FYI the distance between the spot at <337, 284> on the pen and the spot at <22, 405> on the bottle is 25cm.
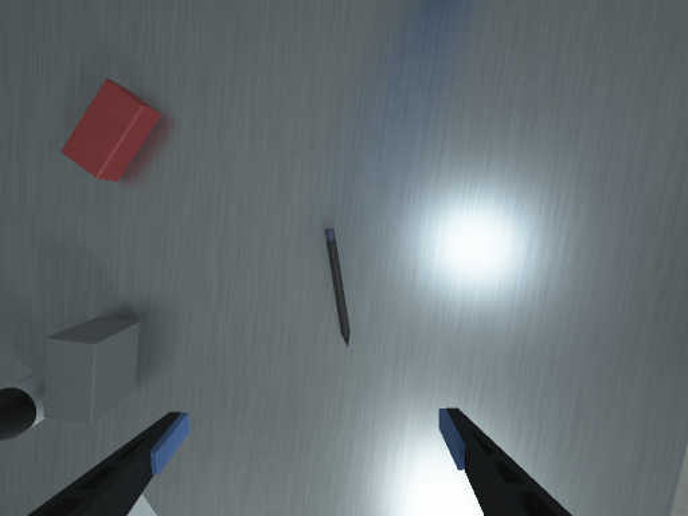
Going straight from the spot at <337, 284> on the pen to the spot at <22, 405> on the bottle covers 25cm.
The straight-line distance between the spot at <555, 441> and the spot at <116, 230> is 42.4cm.
